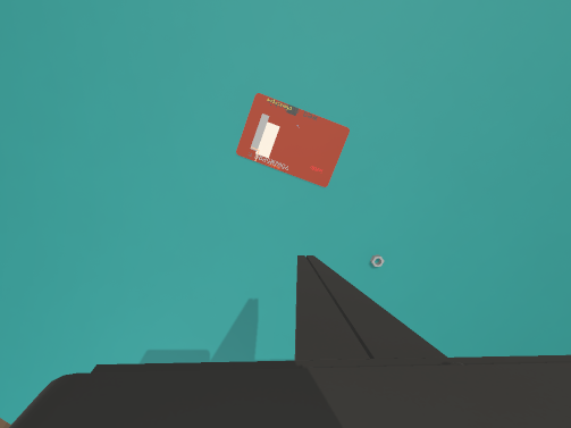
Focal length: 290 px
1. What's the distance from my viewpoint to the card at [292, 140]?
Around 25.4 cm.
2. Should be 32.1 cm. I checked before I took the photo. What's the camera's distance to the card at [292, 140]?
32.1 cm.
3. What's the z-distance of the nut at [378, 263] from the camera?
Around 34.9 cm.
